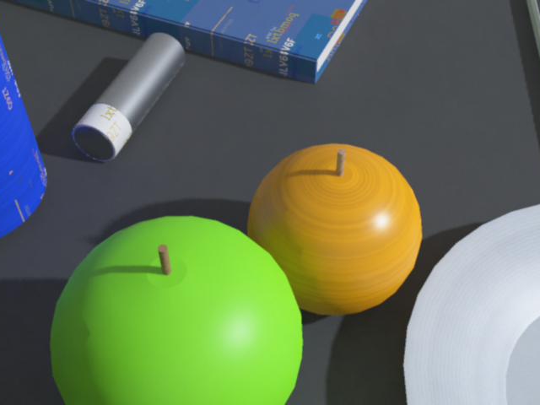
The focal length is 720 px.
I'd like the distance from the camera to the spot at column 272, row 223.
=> approx. 23 centimeters
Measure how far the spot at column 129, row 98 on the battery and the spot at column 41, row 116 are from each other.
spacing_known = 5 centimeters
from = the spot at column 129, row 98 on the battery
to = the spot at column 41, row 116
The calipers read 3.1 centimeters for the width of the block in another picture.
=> 5 centimeters
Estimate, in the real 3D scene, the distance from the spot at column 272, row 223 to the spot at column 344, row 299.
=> approx. 3 centimeters
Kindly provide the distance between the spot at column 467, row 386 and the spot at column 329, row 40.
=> approx. 19 centimeters
